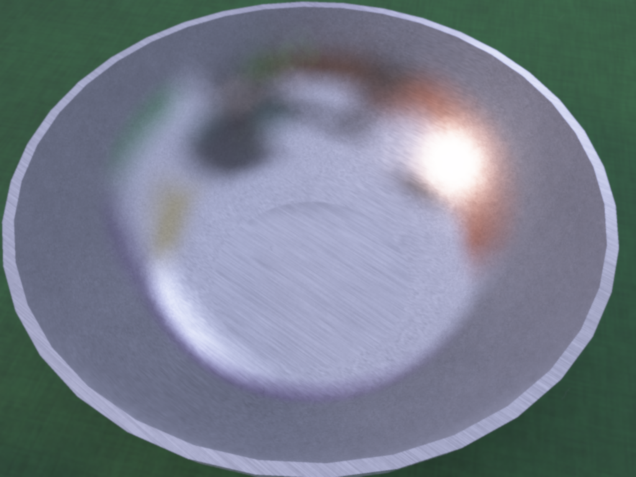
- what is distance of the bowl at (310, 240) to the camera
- around 235 millimeters
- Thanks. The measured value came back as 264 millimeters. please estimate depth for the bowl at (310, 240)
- 264 millimeters
